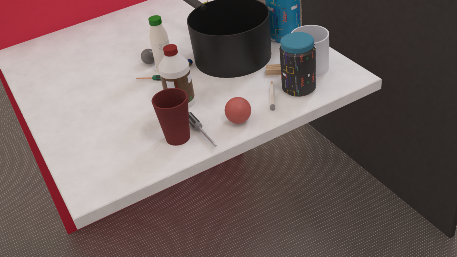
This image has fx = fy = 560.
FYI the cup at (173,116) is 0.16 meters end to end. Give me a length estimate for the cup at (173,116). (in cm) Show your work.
True size = 16.0 cm (your figure)
Answer: 16.0 cm
